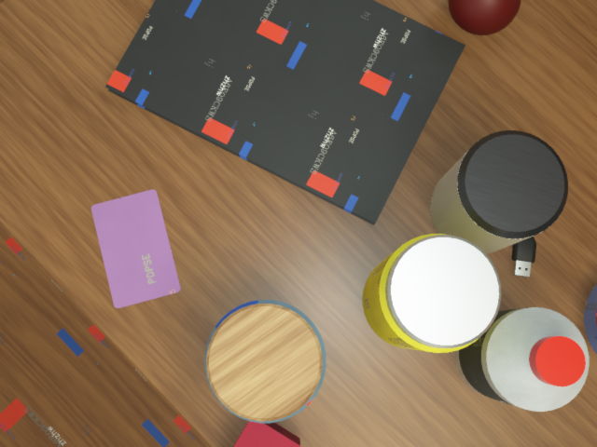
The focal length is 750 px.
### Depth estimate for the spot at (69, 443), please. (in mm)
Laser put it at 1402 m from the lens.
That 1402 m doesn't fit this picture. I'd estimate 1402 millimeters.

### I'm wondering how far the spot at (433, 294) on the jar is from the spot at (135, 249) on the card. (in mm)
~257 millimeters.

